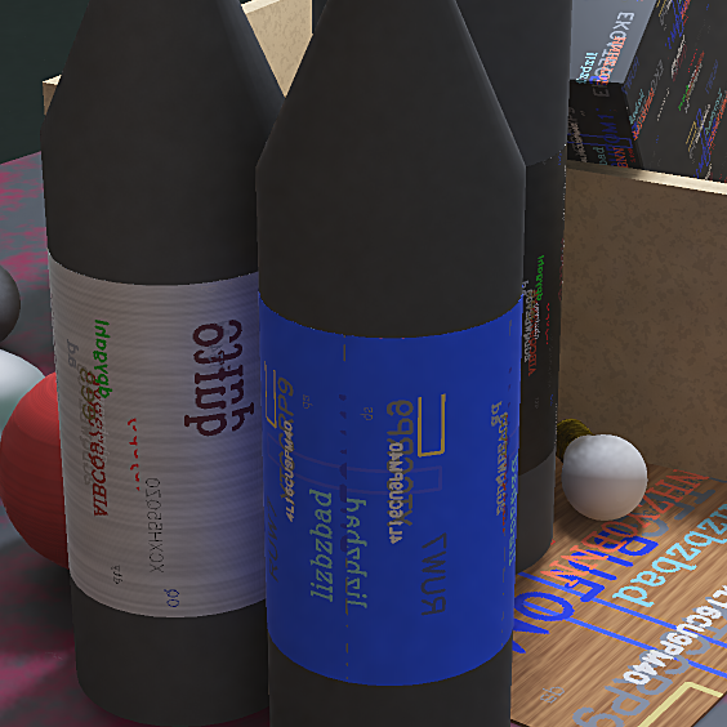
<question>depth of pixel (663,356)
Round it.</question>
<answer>78 centimeters</answer>
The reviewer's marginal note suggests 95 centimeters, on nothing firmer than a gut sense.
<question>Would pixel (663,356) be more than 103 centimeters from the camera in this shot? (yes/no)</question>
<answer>No</answer>
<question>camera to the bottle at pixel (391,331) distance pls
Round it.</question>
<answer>54 centimeters</answer>
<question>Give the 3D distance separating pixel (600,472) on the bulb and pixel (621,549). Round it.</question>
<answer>3 centimeters</answer>
